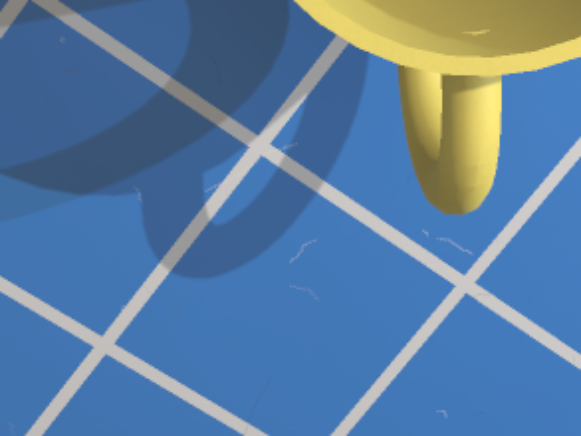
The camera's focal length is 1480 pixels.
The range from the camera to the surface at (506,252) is 13in.
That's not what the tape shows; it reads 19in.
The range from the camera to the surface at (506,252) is 19in.
